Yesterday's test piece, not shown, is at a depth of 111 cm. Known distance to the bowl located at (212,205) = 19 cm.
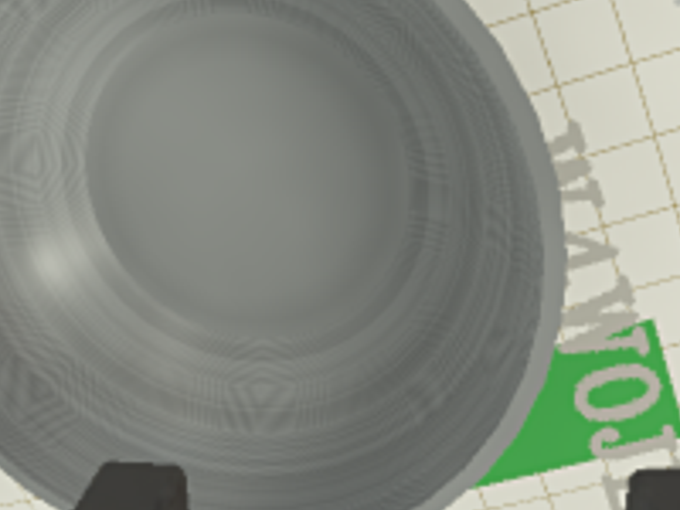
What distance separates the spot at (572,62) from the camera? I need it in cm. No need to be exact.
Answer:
The distance from the camera to the spot at (572,62) is 17 cm.
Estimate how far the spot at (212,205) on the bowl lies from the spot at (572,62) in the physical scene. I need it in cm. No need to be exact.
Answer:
Between the spot at (212,205) on the bowl and the spot at (572,62), the distance is 7 cm.
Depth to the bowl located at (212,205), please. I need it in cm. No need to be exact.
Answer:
The scene depth at the bowl located at (212,205) is 19 cm.
